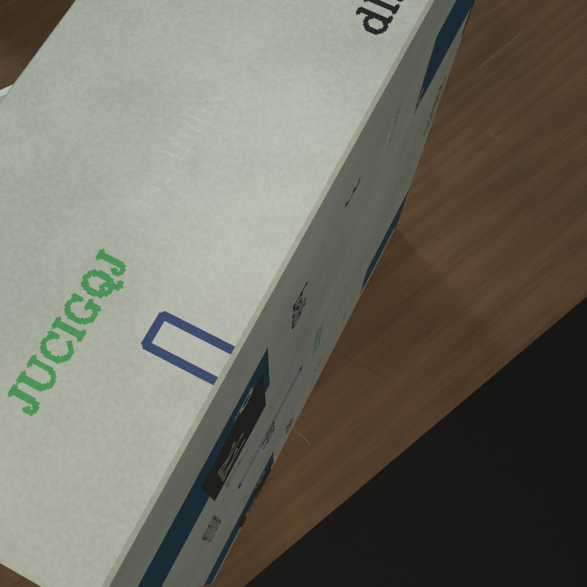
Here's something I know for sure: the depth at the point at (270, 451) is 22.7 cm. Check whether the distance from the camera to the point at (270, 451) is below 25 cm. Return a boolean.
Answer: true
